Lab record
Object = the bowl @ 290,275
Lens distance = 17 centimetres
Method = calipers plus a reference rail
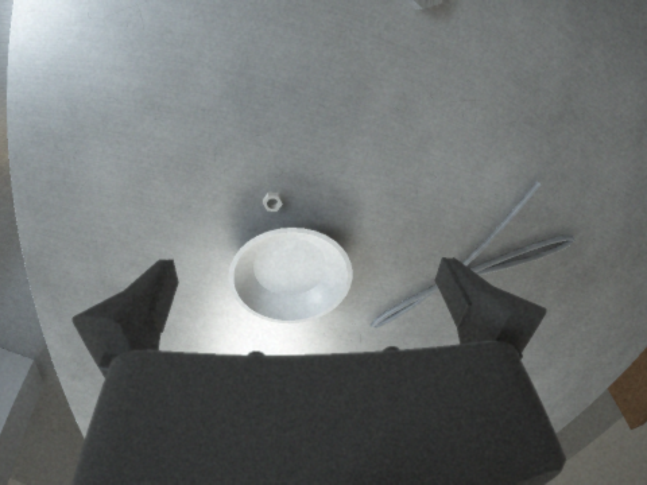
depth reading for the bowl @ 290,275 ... 17 centimetres
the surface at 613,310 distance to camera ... 24 centimetres
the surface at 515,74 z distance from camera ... 13 centimetres
